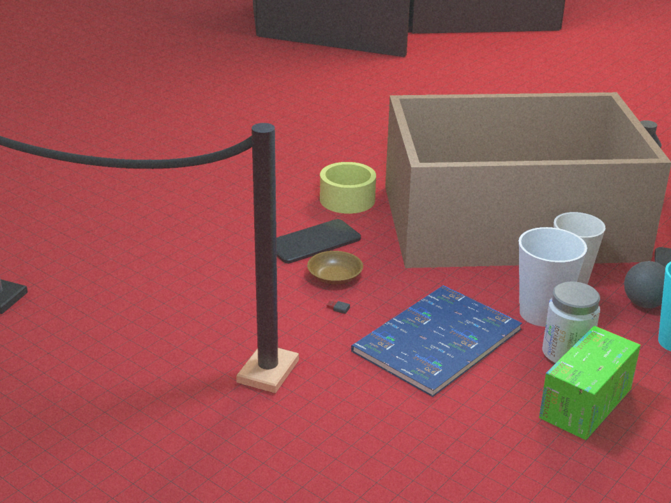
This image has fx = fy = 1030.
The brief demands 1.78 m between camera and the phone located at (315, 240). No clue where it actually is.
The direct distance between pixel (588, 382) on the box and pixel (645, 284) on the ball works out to 0.28 m.
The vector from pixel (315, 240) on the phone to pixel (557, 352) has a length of 0.44 m.
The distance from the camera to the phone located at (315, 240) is 1.61 m.
